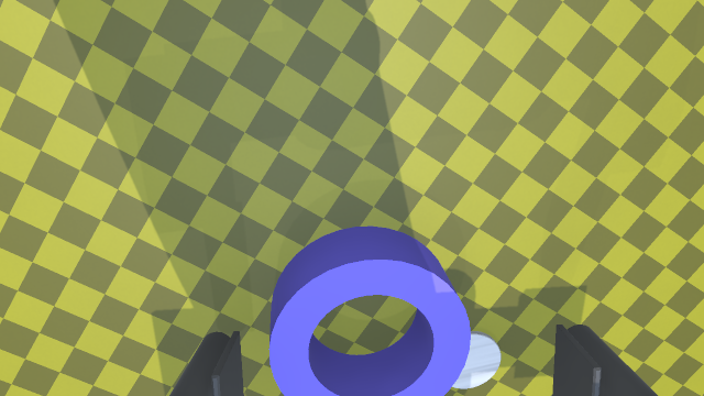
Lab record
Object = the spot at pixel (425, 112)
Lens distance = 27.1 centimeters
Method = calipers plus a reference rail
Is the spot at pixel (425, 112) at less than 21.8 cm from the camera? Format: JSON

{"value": false}

